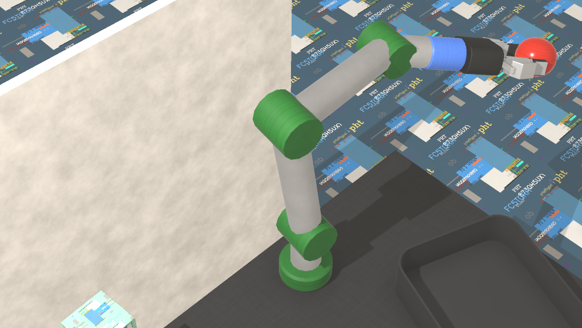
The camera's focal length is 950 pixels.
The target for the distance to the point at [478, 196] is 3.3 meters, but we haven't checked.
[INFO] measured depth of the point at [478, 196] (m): 2.6
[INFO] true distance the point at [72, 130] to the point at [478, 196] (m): 1.4
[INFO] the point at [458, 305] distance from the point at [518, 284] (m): 0.1
